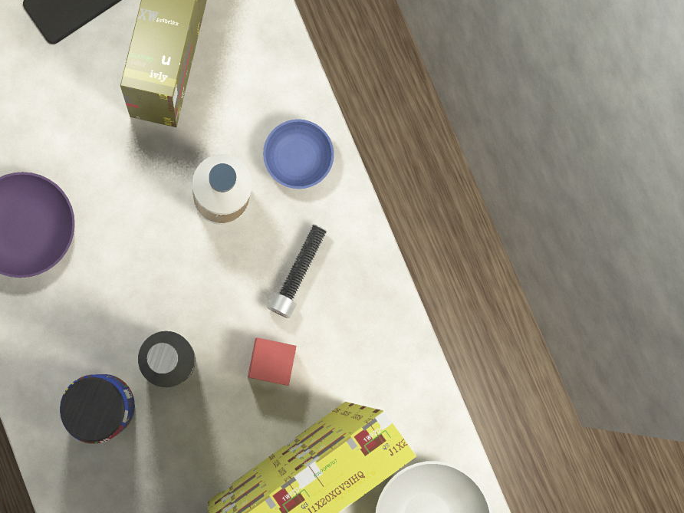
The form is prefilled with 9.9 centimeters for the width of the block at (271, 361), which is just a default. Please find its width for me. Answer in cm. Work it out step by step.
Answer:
Depth ≈ 125.6 cm
Opposite edges: (252, 357), (292, 365)
Apparent size = √((292 - 252)² + (365 - 357)²) = 41 px
Focal length ≈ 1090 px
Physical size = depth · apparent size / focal length = 125.6 · 41 / 1090 = 4.7 cm
